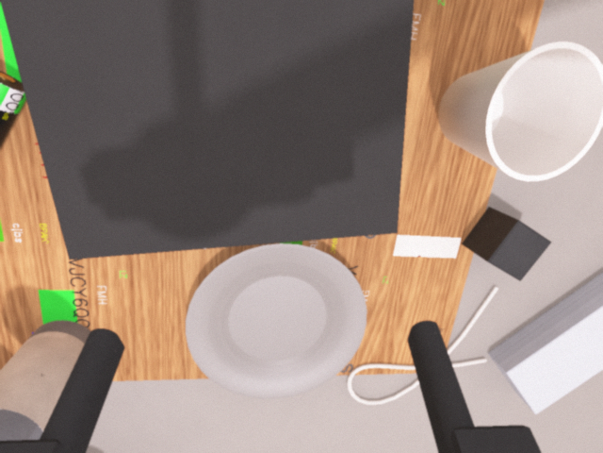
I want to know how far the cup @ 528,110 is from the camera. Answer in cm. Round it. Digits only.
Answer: 26
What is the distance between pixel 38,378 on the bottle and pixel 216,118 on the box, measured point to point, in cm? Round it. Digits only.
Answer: 20
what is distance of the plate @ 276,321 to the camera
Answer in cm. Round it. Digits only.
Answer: 31
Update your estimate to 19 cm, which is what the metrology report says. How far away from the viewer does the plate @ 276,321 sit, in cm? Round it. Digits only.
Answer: 19
